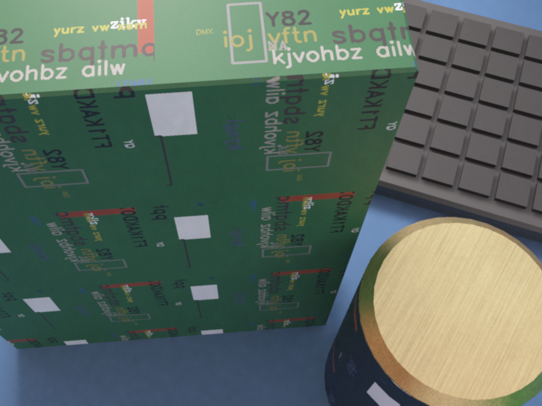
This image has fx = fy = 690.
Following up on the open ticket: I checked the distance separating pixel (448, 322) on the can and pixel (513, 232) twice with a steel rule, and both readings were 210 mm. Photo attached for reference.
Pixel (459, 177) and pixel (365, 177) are 234 mm apart.
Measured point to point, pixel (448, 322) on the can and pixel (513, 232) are 210 mm apart.
